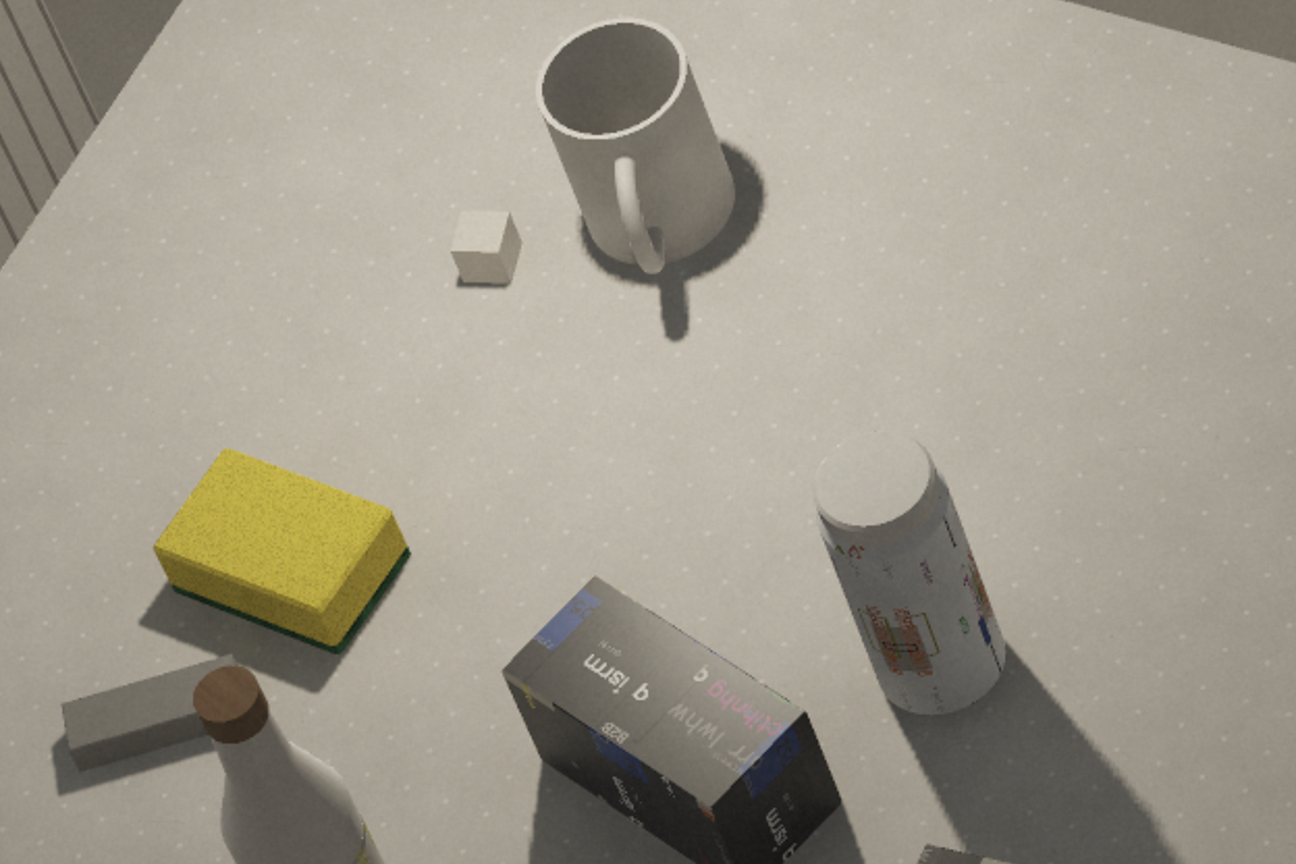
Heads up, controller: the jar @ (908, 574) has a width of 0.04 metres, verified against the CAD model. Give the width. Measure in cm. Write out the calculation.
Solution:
Real size ≈ 4.0 cm (your figure)
There's nothing to calculate: the width is 4.0 cm.
